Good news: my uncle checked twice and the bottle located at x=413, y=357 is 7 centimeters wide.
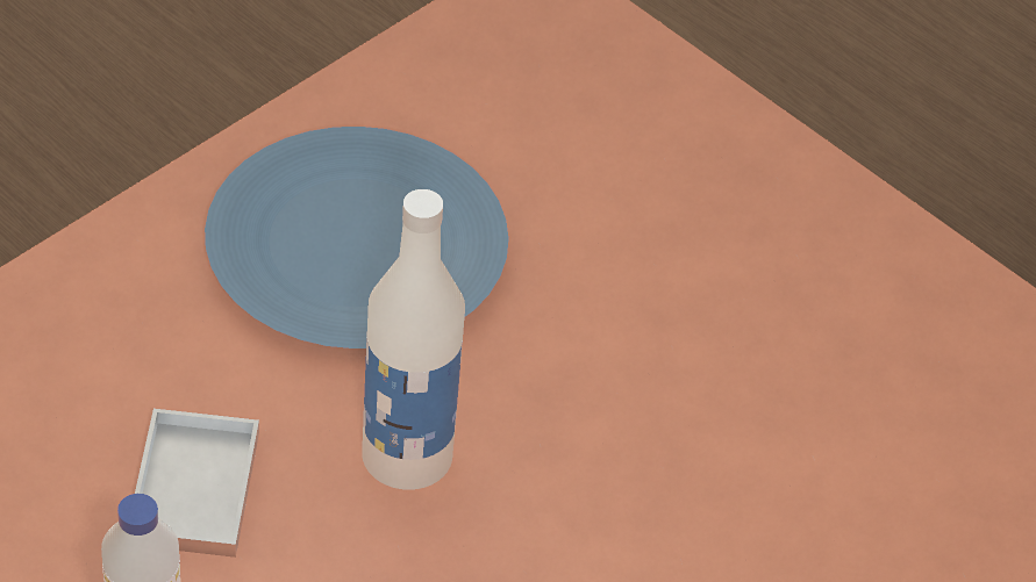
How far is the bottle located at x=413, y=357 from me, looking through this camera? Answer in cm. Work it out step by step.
Real size ≈ 7.0 cm (given)
Endpoints: (367, 335), (462, 343)
Size in the image = √((462 − 367)² + (343 − 335)²) = 95 px
Focal length ≈ 2720 px
Distance = focal length × real size / size in the image = 2720 × 7.0 / 95 = 200.4 cm
